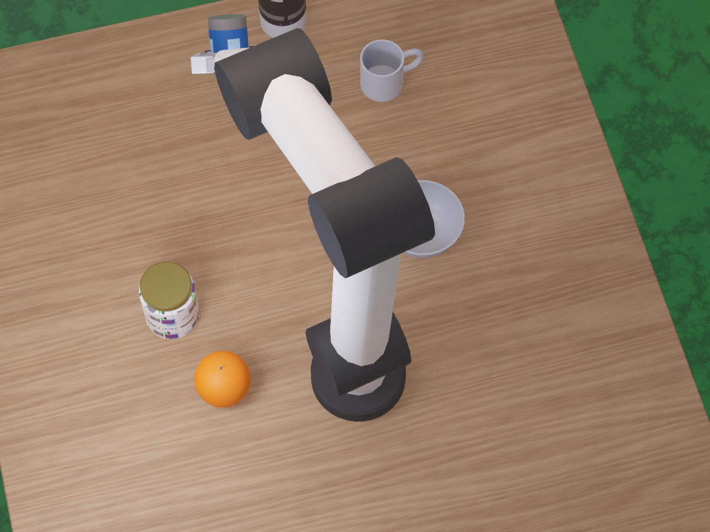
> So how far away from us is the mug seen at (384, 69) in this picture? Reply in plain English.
2.94 m, roughly.
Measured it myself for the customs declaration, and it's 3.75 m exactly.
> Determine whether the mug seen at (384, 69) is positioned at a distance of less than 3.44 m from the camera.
no
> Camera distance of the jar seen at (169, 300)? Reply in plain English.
That's 3.38 m.
